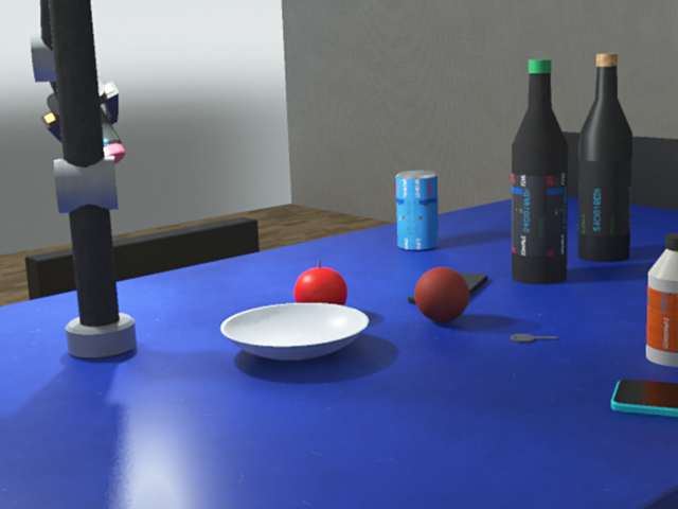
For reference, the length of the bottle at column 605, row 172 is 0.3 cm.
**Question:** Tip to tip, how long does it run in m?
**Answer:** 0.3 cm can't be right. It looks like about 0.302 metres.

